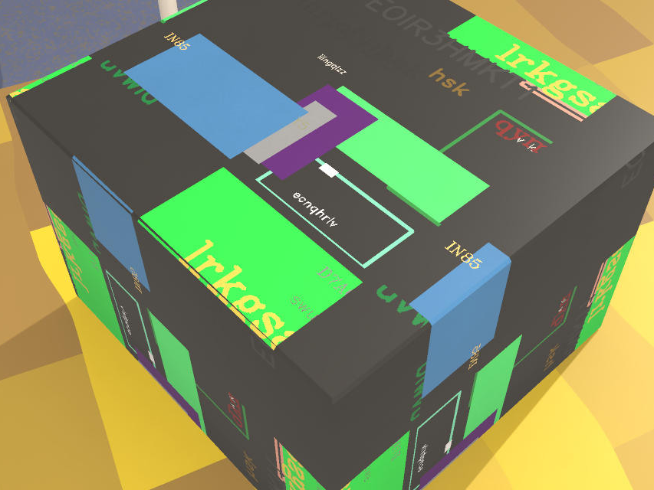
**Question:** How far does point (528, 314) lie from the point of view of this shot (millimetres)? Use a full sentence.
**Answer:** The distance from the camera to point (528, 314) is 224 millimetres.

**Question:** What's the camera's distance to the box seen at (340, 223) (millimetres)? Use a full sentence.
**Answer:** Along the camera's viewing axis, the box seen at (340, 223) is 200 millimetres out.

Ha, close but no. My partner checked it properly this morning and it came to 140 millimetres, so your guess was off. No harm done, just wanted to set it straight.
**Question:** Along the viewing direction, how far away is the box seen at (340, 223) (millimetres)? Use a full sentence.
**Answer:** The scene depth at the box seen at (340, 223) is 140 millimetres.

